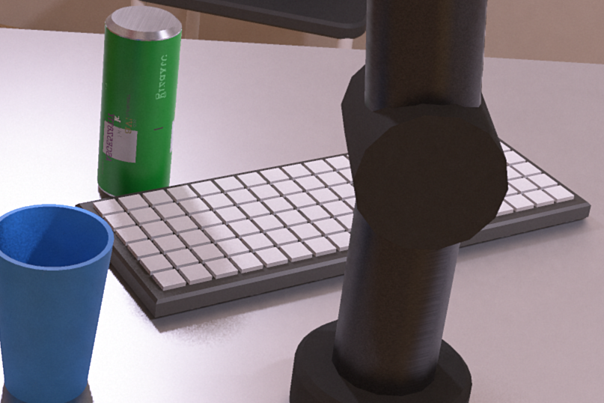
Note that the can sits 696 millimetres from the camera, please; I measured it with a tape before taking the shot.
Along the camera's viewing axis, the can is 696 millimetres out.
